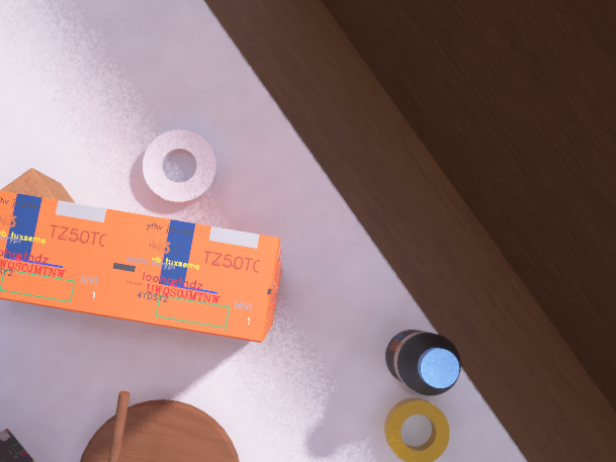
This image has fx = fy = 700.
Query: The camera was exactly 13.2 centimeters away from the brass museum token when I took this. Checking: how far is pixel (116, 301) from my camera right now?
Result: Roughly 36.1 centimeters.
